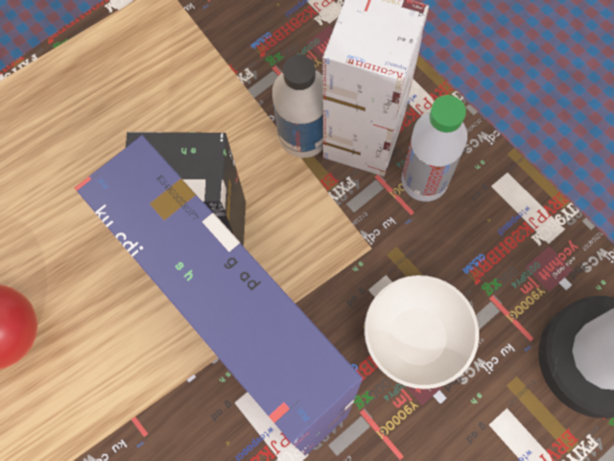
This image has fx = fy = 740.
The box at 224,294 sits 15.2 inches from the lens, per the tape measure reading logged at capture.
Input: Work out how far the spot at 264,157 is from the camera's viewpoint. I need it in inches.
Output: 27.9 inches
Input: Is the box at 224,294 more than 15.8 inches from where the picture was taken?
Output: no
